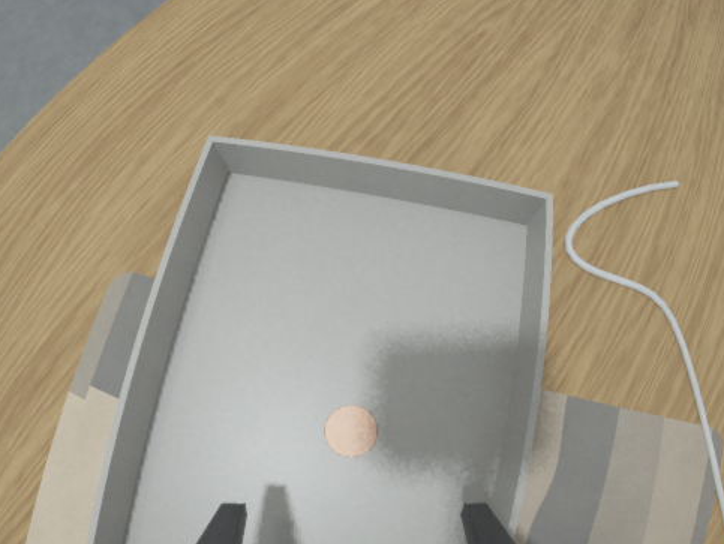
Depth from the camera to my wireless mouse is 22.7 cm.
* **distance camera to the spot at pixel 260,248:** 19.6 cm
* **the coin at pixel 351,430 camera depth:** 16.9 cm
